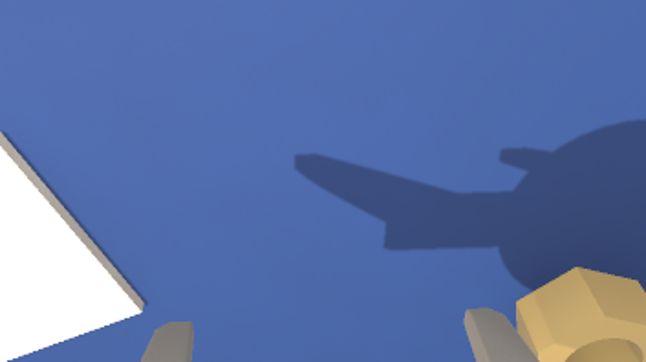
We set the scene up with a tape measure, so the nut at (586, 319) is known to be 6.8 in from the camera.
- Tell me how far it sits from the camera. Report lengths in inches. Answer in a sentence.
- It's 6.8 in, as stated.
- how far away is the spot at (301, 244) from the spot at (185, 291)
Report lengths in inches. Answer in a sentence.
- It comes to 1.4 in.
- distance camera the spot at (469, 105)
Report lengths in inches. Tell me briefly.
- Depth: 5.9 in.
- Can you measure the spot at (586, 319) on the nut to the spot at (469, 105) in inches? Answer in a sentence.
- It comes to 2.6 in.
